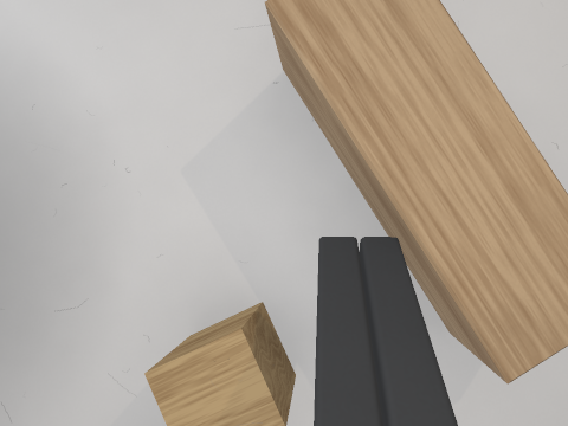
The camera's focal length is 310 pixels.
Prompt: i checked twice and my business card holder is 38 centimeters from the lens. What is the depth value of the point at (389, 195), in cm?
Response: 8.2 centimeters

